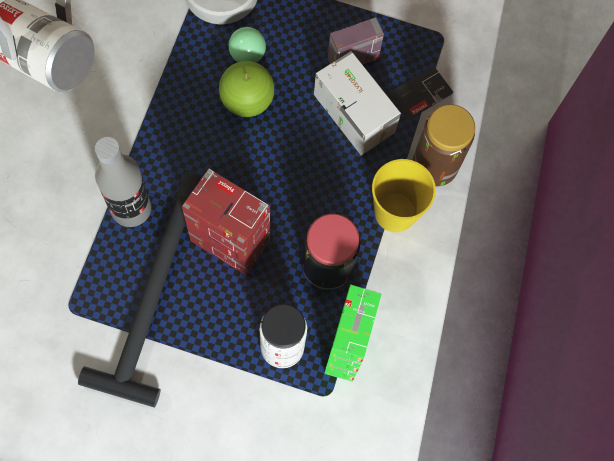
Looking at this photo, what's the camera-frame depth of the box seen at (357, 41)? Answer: Roughly 1.5 m.
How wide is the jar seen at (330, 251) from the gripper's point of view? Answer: Roughly 0.07 m.
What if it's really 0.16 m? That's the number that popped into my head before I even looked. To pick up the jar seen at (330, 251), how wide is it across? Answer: Roughly 0.07 m.
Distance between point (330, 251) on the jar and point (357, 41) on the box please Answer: Roughly 0.34 m.
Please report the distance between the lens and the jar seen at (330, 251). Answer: Roughly 1.35 m.
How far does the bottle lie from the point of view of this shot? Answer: Roughly 1.35 m.
